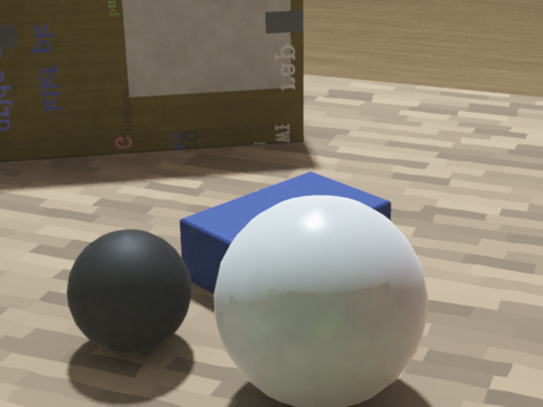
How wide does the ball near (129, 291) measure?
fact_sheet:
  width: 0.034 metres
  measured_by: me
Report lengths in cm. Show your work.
Physical size = 3.4 cm, as given
No estimate is needed, so the answer is 3.4 cm.
